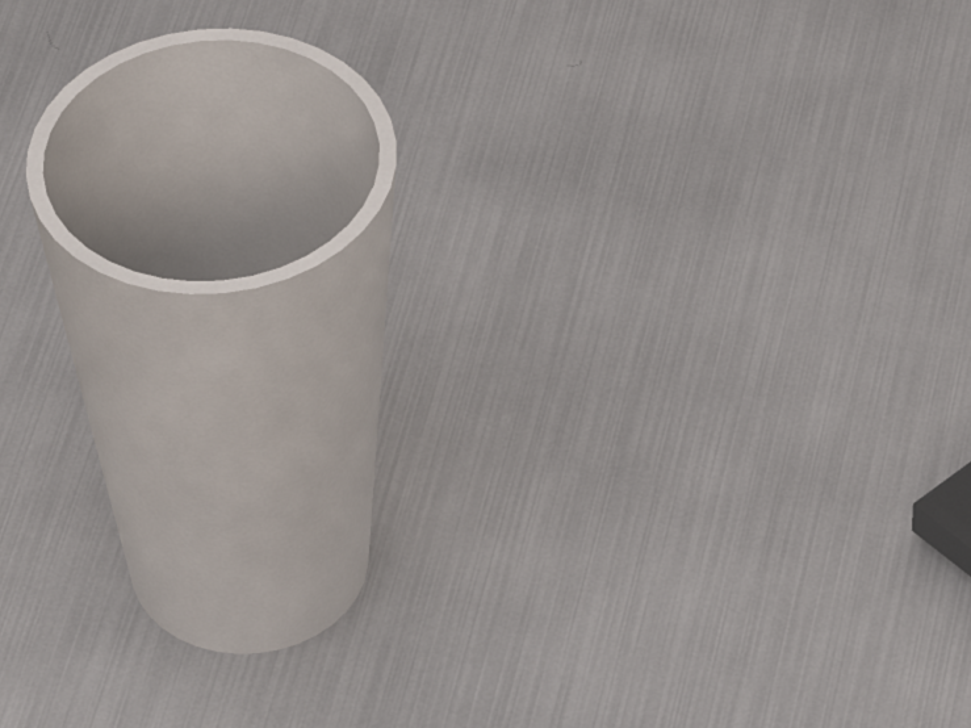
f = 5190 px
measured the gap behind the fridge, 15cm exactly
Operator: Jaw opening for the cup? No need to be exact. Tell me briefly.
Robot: The span of the cup from edge to edge is 6cm.
